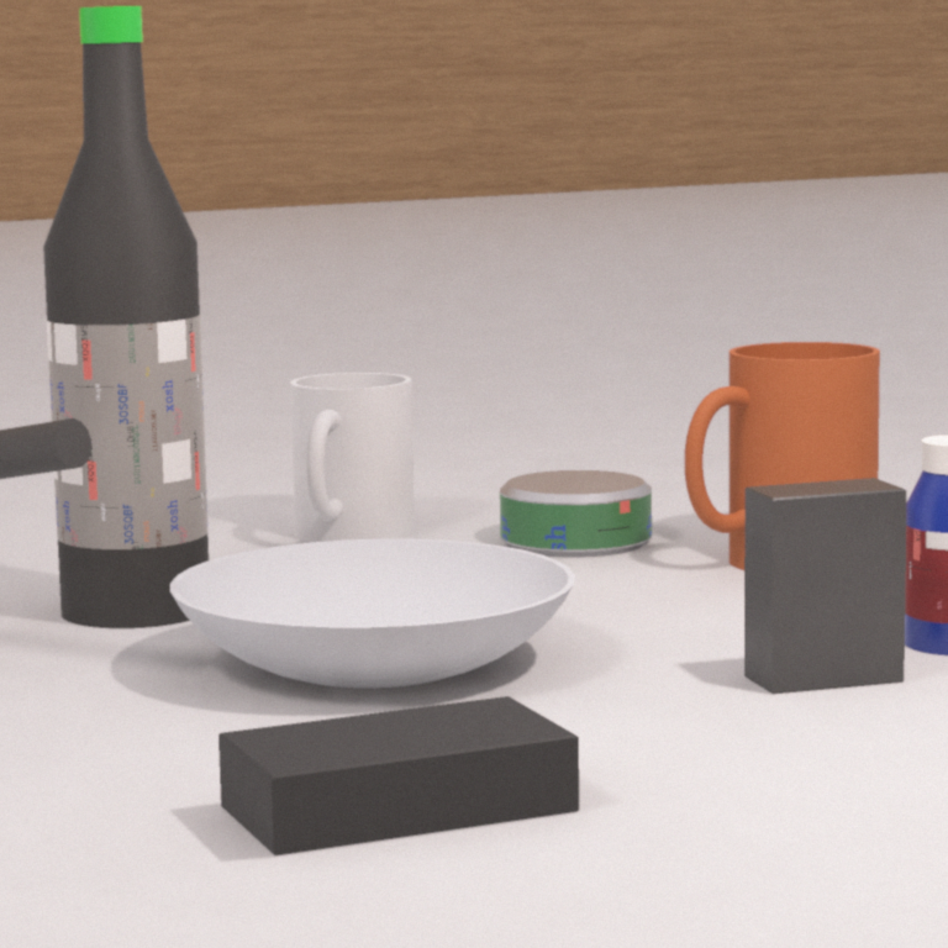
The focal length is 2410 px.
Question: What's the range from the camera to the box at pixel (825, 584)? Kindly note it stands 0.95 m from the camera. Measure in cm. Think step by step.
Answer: Depth = 95.0 cm (from the question)
There's nothing to calculate: the depth is 95.0 cm.
